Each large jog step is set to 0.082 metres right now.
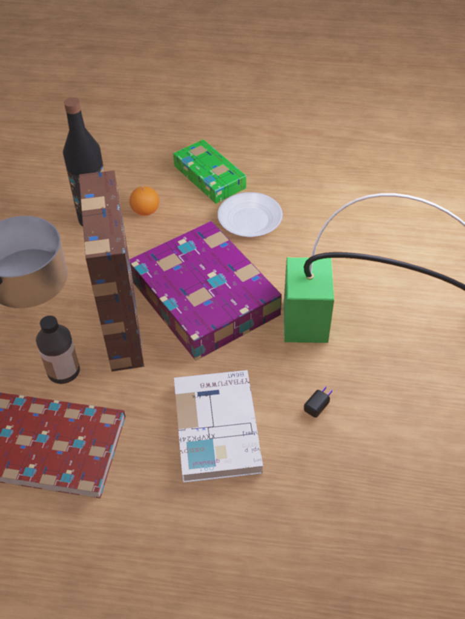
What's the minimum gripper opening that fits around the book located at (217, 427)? 0.13 metres.
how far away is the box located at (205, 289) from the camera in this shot 1.46 metres.
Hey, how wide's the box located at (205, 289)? 0.21 metres.
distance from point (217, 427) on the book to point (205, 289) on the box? 0.29 metres.
